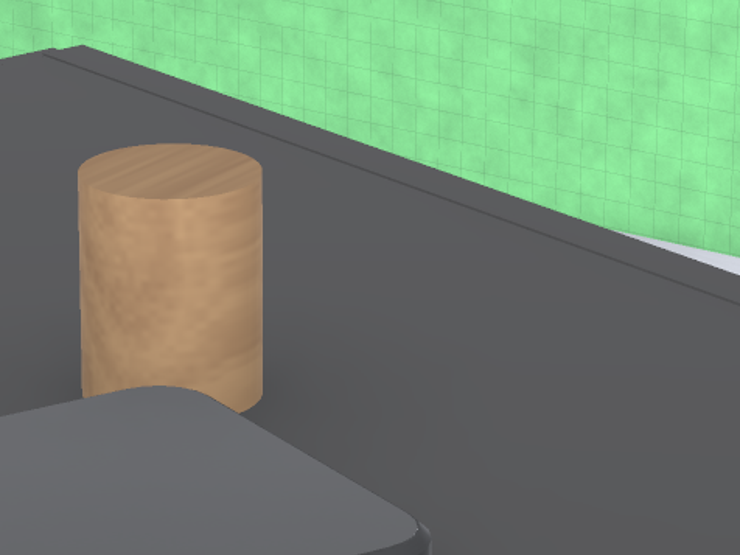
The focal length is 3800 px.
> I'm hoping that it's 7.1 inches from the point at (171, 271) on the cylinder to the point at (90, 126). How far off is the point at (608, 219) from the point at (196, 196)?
173.6 inches
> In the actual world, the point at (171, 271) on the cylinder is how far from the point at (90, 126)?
6.4 inches
